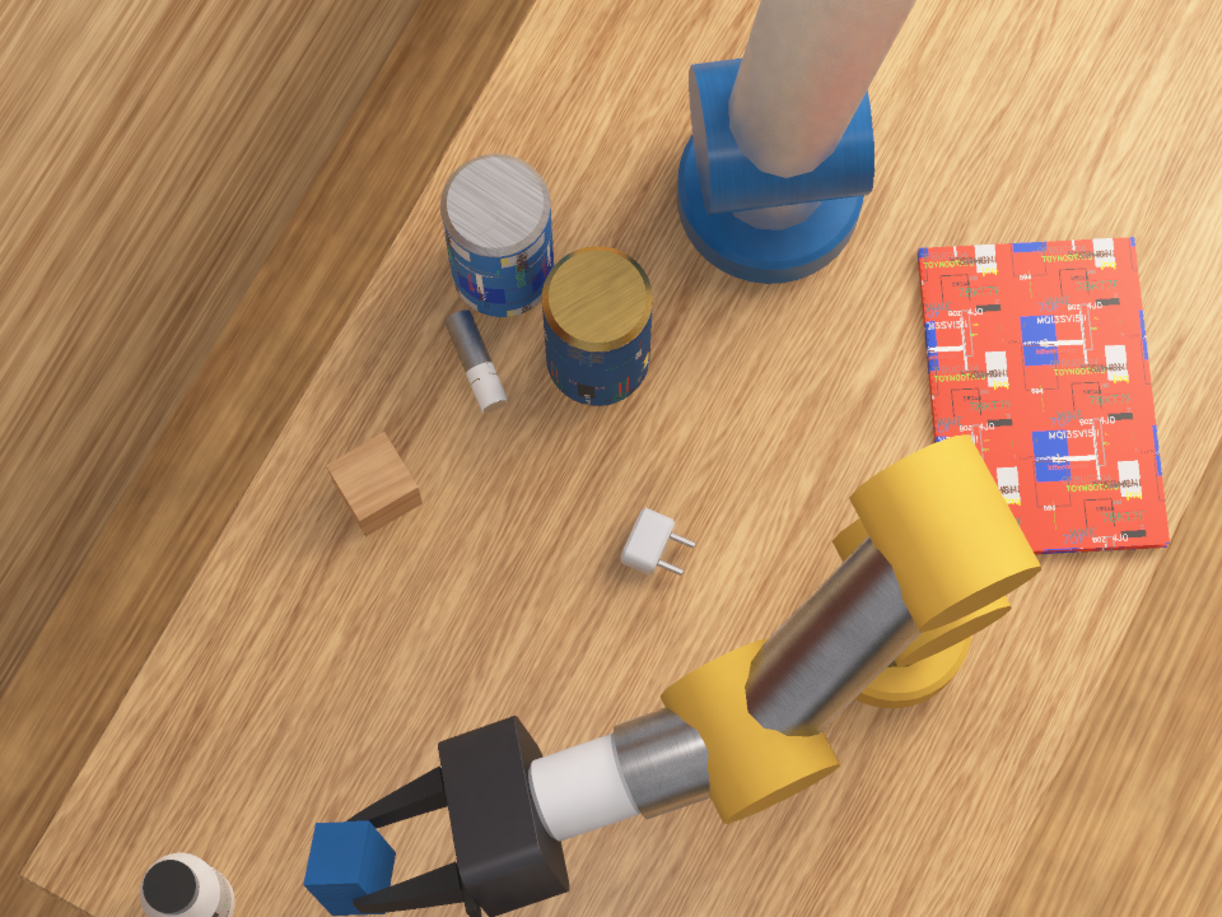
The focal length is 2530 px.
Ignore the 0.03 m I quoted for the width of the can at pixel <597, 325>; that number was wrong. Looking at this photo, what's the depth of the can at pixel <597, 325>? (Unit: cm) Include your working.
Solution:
True size ≈ 6.3 cm
Endpoints: (544, 326), (651, 326)
Size in pixels = 651 - 544 = 107 px
Distance from the camera = focal length * true size / size in pixels = 2530 * 6.3 / 107 = 149.0 cm
